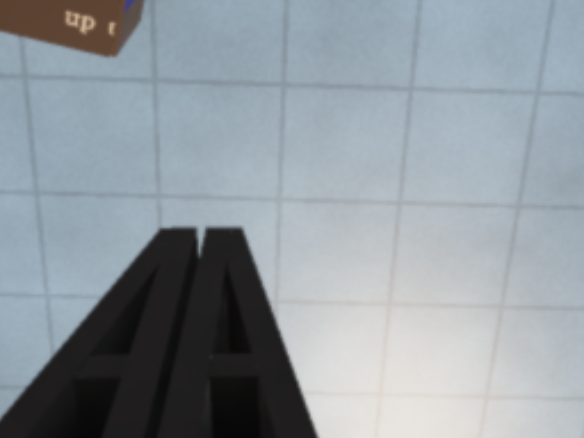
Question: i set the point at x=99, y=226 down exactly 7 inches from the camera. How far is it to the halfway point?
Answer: It works out to 3.5 inches.

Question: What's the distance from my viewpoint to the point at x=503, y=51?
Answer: In camera coordinates, the point at x=503, y=51 has a depth of 6.3 inches.

